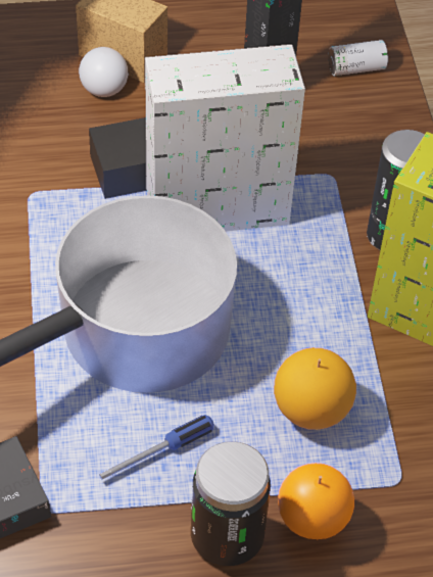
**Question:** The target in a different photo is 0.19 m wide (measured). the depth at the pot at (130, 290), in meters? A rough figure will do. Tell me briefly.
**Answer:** Roughly 1.38 m from the viewpoint.

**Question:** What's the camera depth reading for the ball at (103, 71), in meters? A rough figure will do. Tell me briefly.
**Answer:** 1.52 m, roughly.

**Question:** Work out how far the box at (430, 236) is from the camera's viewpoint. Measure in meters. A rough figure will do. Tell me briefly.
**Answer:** I'd say 1.25 m.

